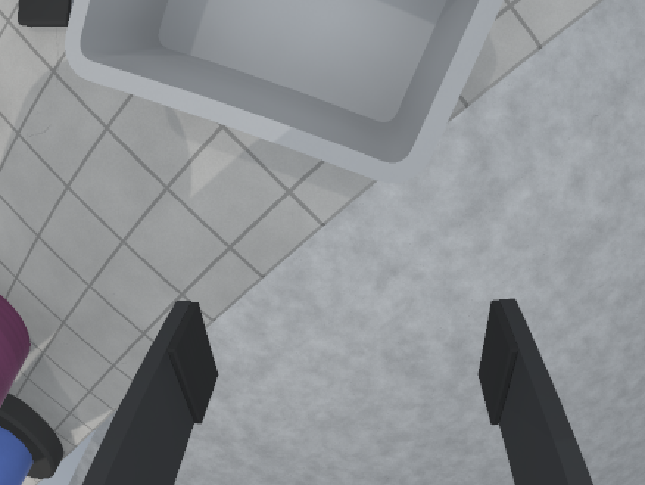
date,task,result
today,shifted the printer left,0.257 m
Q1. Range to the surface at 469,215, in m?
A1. 1.044

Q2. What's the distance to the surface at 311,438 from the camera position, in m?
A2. 1.442

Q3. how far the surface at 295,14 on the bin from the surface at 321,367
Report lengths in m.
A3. 1.221

